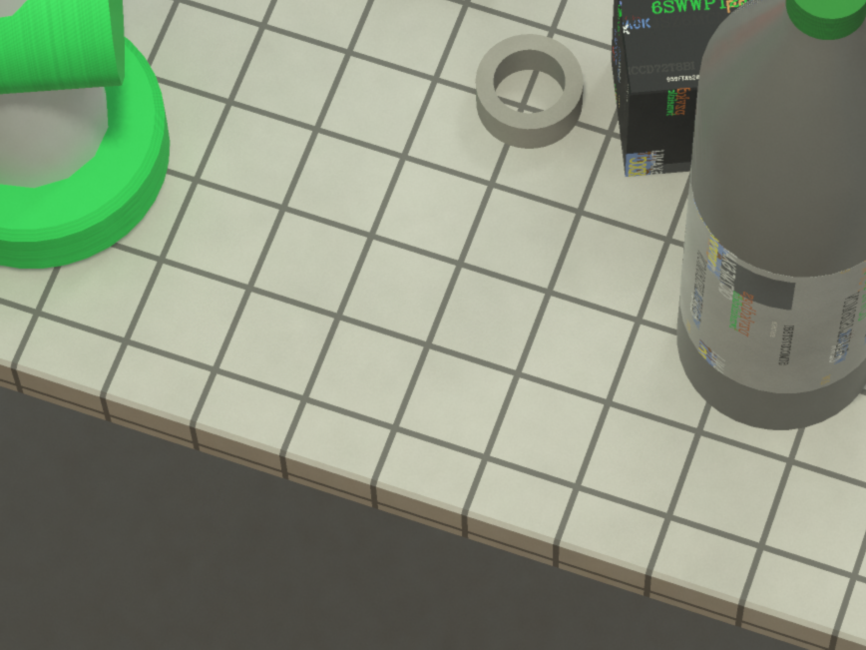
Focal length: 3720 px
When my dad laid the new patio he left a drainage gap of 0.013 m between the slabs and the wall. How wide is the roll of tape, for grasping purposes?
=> 0.05 m
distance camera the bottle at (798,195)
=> 1.4 m
